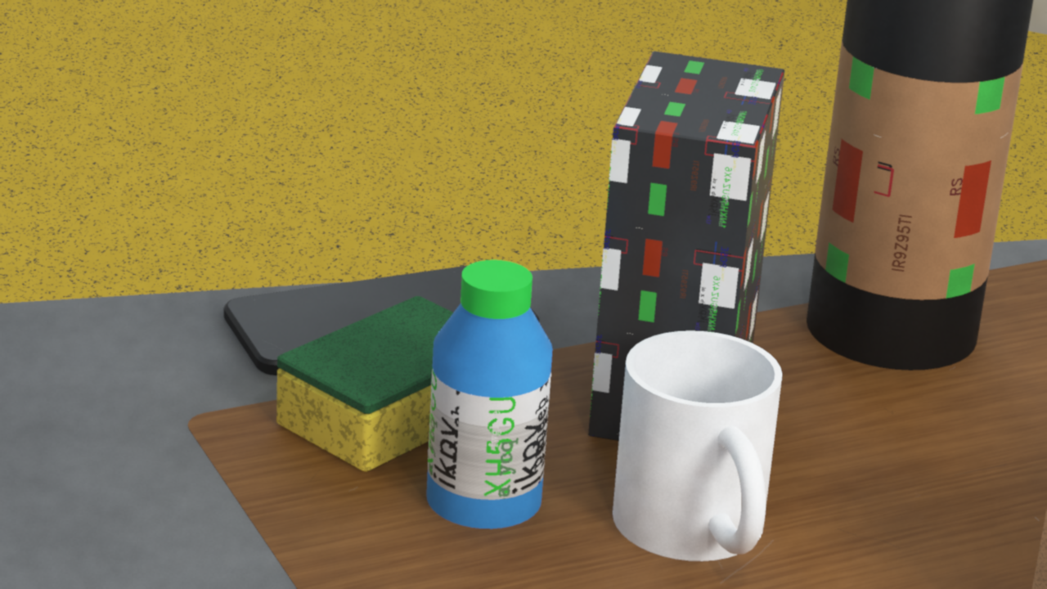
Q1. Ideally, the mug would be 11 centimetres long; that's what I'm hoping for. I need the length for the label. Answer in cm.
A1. around 10.1 centimetres

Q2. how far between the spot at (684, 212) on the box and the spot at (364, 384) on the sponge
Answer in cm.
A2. around 16.3 centimetres

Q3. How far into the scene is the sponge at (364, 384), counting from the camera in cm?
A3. around 106.9 centimetres

